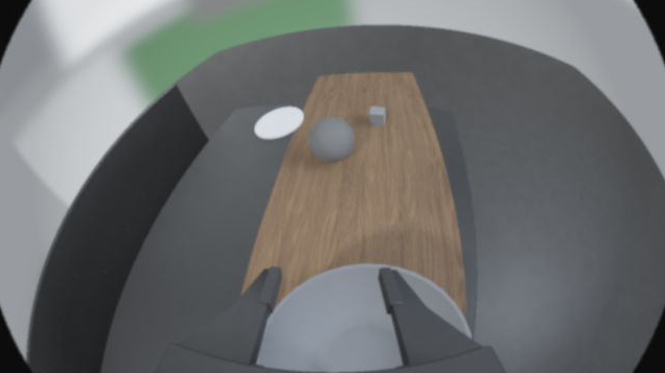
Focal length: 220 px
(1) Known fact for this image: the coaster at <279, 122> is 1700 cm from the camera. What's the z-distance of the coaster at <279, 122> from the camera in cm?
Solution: That 1700 cm doesn't fit this picture. I'd estimate 41.8 cm.
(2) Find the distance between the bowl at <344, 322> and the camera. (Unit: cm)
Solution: 18.8 cm.
